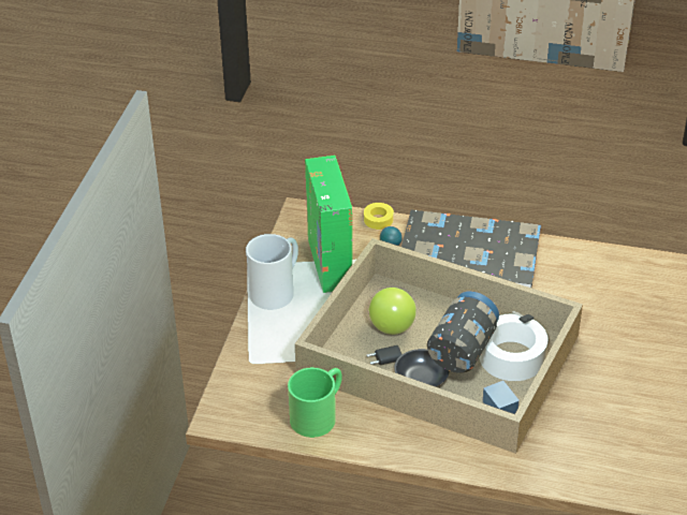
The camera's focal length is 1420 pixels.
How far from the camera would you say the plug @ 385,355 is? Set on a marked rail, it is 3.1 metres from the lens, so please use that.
3.1 metres.
